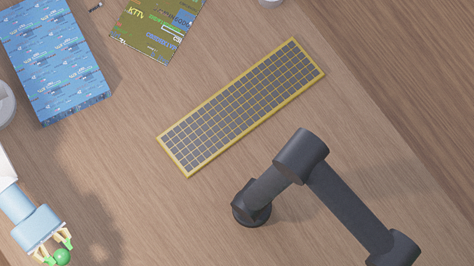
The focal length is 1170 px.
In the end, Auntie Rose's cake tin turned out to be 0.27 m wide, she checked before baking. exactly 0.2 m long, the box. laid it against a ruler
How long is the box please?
0.2 m
